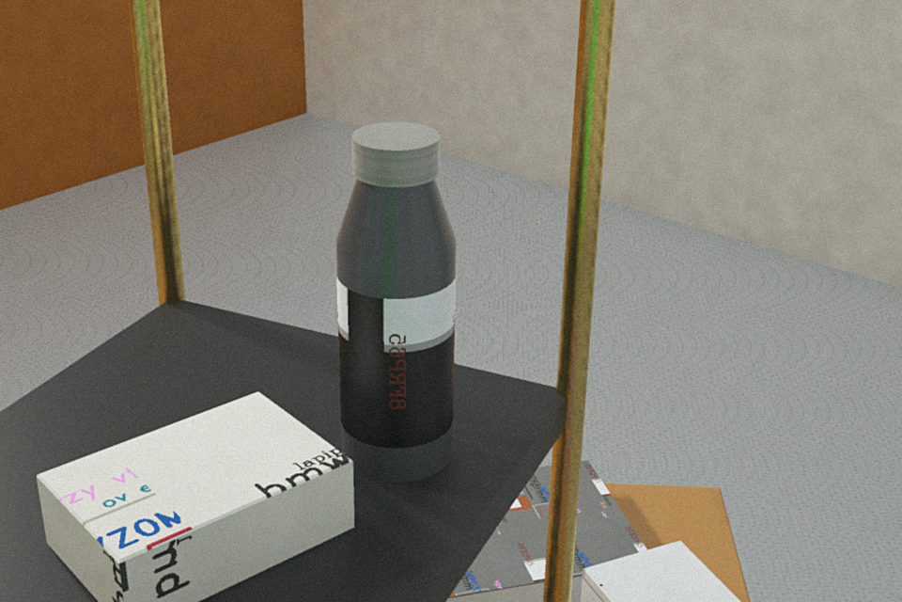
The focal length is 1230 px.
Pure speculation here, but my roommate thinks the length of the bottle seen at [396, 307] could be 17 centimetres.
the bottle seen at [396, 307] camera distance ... 42 centimetres
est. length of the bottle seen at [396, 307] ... 13 centimetres
